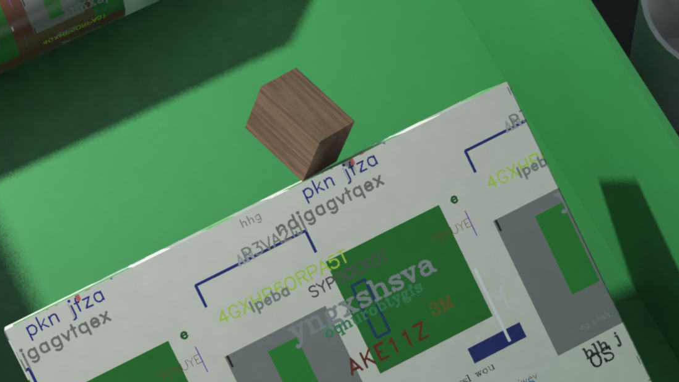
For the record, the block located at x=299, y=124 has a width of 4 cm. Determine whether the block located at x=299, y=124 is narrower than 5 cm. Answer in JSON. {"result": true}
